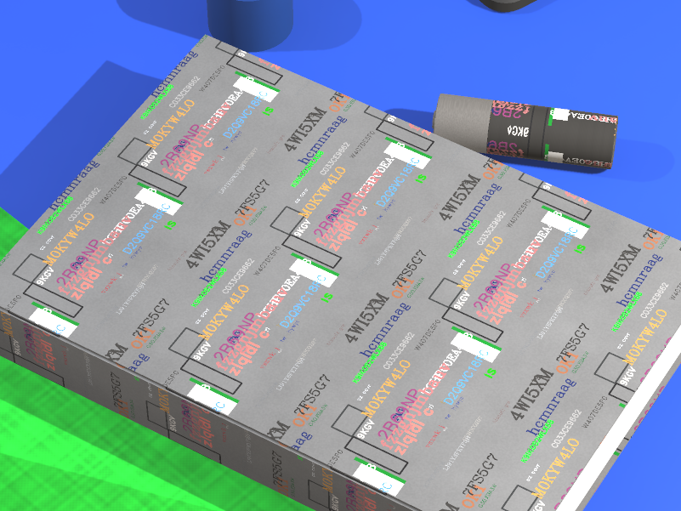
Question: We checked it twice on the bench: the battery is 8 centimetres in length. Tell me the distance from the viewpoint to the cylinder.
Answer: 122.6 centimetres

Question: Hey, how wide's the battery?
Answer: 2.3 centimetres

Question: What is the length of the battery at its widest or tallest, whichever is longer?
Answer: 8 centimetres

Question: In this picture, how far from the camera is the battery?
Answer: 119.3 centimetres

